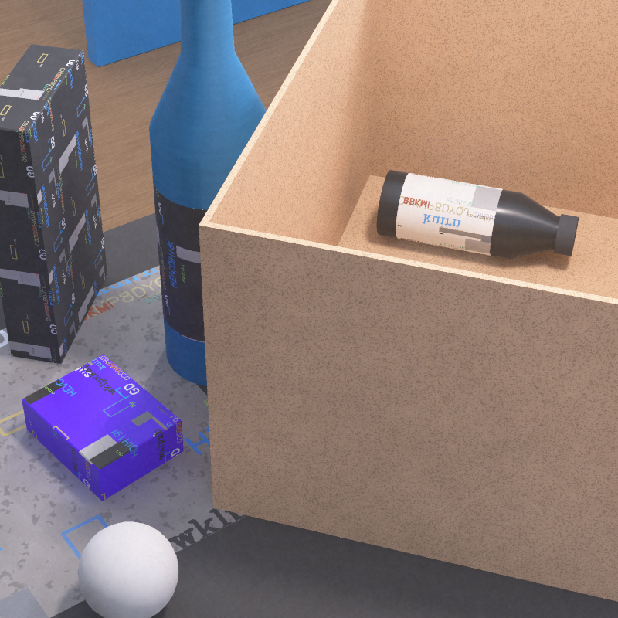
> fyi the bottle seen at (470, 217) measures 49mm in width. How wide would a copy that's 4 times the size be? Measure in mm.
That comes to 196mm.
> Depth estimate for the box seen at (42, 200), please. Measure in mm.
That's 868mm.
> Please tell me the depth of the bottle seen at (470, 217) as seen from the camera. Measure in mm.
Depth: 1016mm.
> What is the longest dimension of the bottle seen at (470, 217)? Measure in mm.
148mm.
